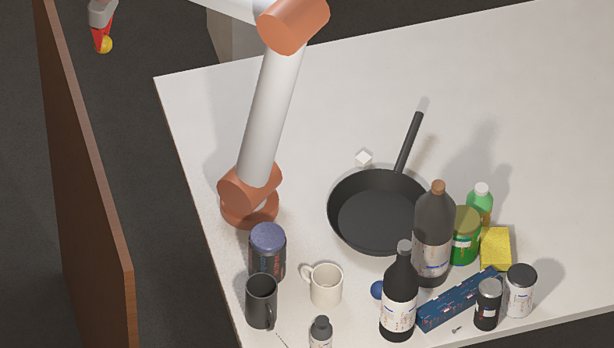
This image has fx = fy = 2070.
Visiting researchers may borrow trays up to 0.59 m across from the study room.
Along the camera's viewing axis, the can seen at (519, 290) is 4.41 m out.
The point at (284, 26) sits 4.02 m from the camera.
